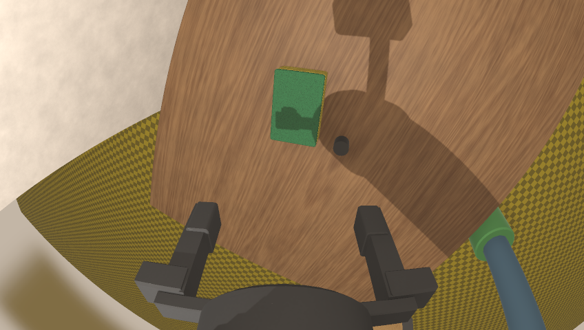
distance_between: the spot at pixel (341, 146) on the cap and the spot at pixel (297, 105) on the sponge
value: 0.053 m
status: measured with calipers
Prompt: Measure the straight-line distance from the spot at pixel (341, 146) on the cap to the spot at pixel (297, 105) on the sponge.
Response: I get 0.053 m.

